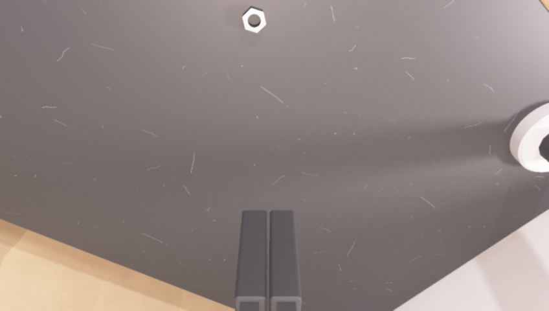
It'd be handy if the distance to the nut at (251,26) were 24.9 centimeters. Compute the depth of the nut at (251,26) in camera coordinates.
35 centimeters
